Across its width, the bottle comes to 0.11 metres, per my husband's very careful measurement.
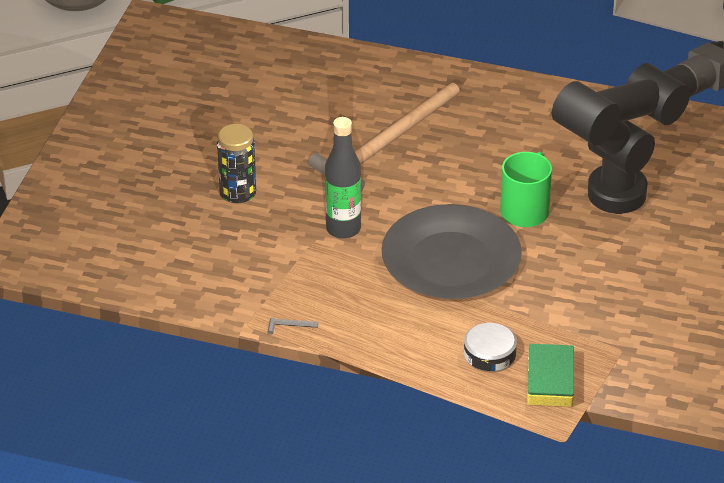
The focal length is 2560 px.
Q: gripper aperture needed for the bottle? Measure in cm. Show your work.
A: True size = 11.0 cm (your figure)
There's nothing to calculate: the width is 11.0 cm.
